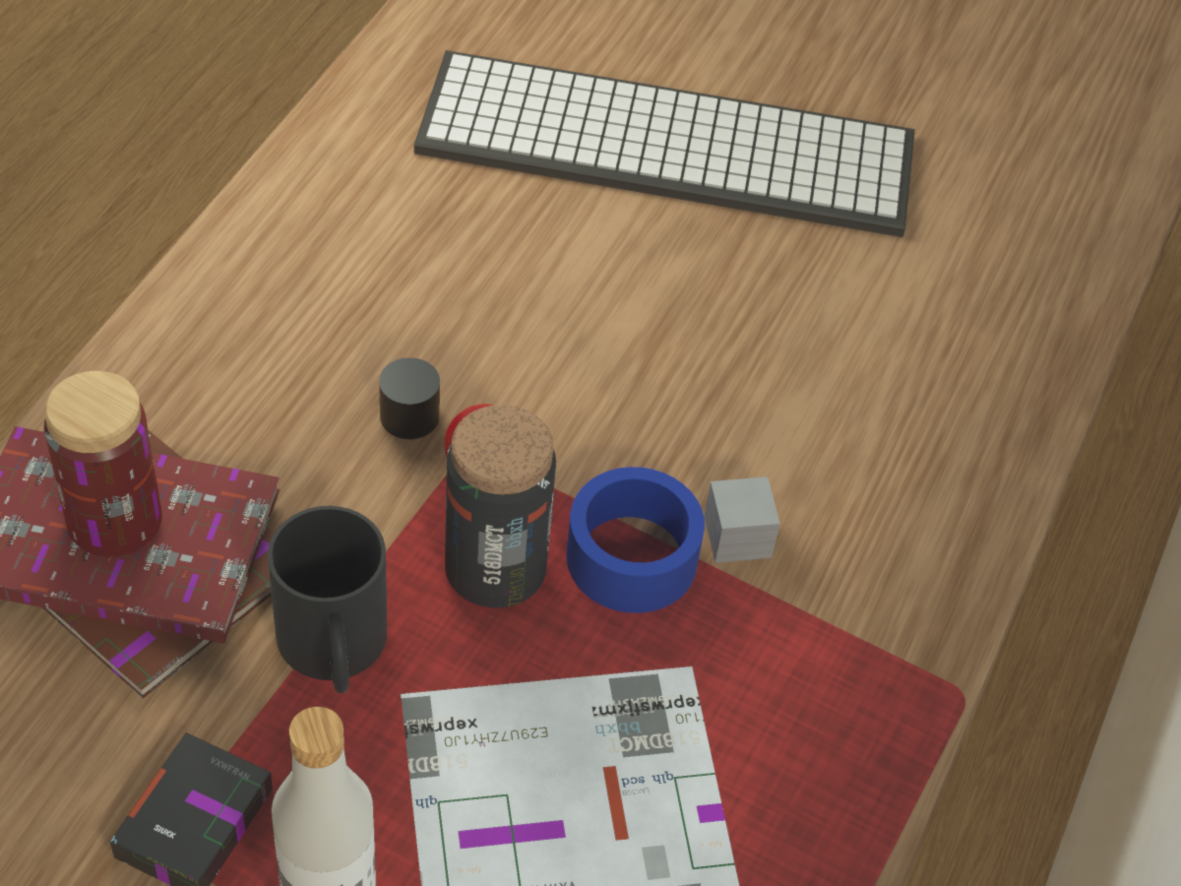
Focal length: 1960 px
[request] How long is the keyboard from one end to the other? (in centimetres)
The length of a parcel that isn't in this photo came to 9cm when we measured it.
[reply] 43.2cm
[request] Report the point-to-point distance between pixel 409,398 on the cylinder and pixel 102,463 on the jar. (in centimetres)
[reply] 26.6cm
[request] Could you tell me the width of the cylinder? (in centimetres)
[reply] 4.5cm
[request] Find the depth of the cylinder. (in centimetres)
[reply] 149.4cm
